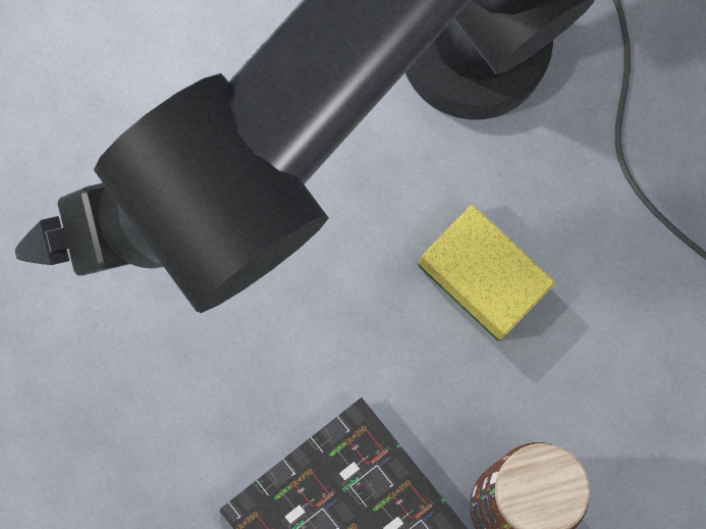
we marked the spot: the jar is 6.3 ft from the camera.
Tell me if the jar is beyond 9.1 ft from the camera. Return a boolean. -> False
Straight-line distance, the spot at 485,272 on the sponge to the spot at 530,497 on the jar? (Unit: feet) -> 0.7 ft.
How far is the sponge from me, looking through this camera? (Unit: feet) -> 6.7 ft.
